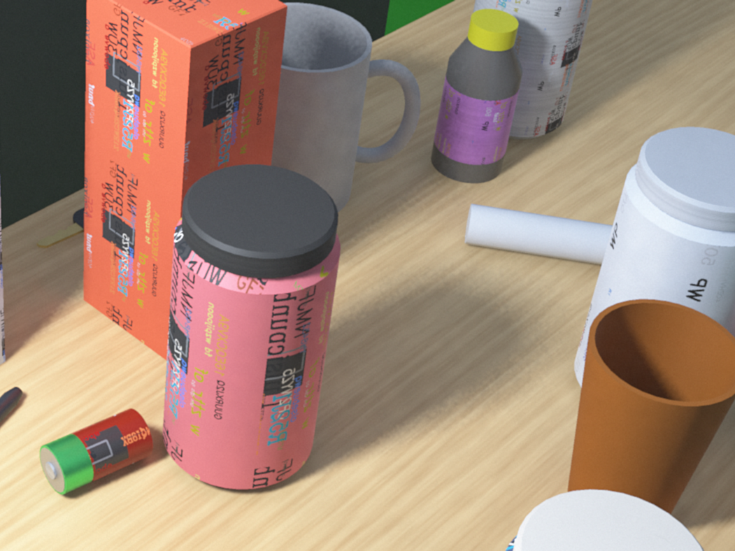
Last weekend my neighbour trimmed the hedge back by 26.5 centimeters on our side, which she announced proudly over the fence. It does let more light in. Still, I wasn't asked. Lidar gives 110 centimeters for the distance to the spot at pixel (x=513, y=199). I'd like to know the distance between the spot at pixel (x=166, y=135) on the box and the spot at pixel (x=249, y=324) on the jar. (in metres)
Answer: Roughly 0.129 meters
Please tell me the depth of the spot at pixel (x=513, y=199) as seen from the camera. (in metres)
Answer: 1.1 meters
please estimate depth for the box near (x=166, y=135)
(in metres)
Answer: Roughly 0.826 meters
